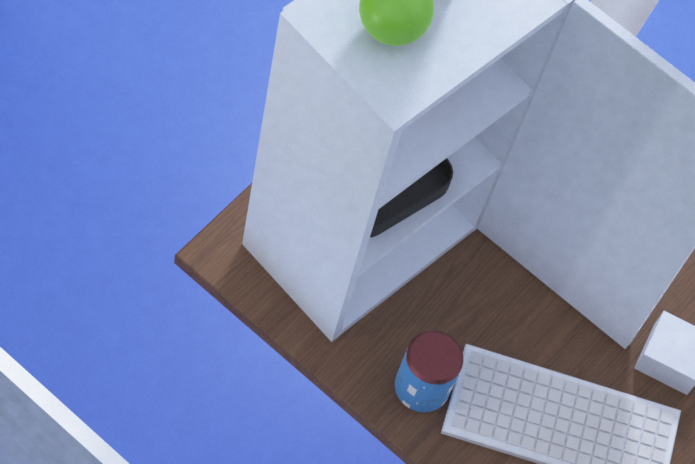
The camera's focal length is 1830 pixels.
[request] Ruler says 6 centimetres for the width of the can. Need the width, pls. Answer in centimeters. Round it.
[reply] 6 centimetres
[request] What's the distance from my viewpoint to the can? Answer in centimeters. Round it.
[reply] 194 centimetres
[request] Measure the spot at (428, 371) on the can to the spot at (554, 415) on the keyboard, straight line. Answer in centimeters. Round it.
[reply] 17 centimetres
